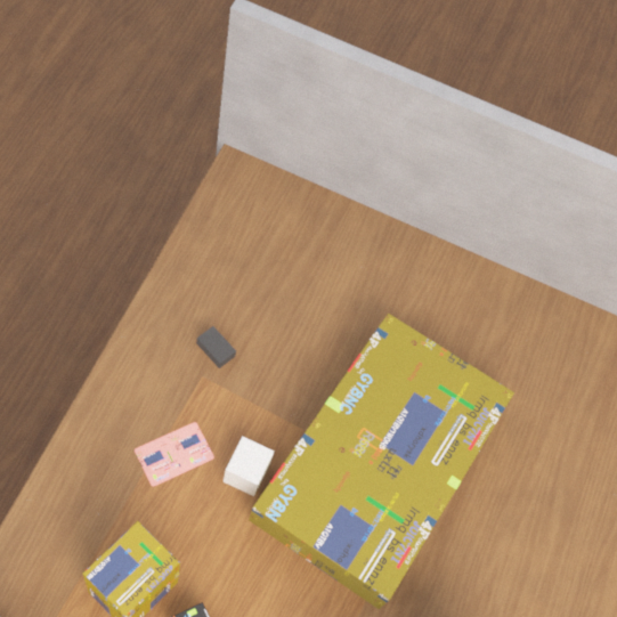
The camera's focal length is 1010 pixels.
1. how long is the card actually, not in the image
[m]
0.09
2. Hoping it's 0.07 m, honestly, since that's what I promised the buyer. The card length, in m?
0.09
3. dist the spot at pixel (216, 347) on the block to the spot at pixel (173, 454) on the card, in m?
0.15
